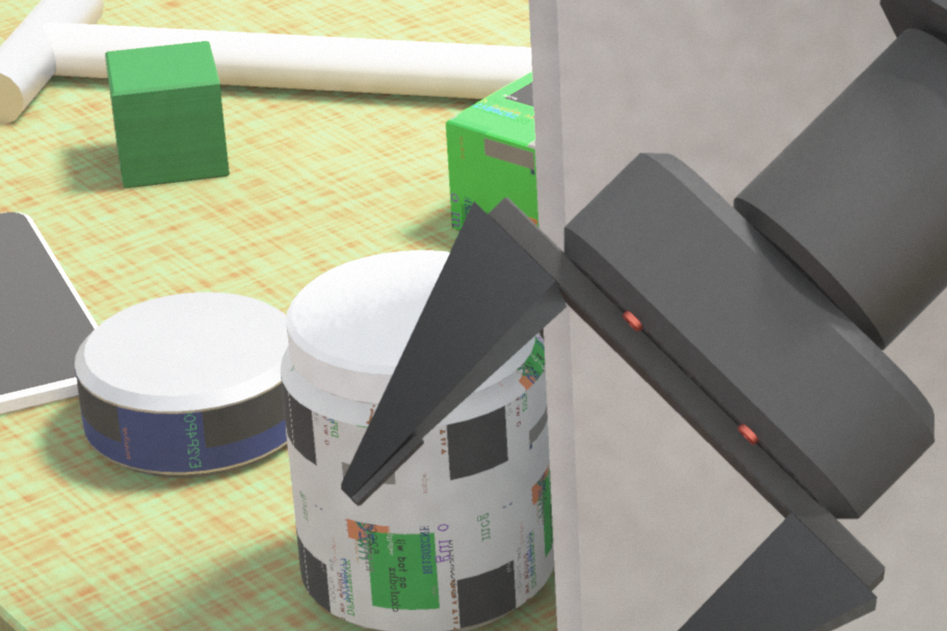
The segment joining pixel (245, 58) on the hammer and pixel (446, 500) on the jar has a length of 454 millimetres.
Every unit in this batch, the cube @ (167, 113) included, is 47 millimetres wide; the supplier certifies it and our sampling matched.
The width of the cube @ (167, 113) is 47 millimetres.
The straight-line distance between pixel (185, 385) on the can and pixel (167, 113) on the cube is 238 millimetres.
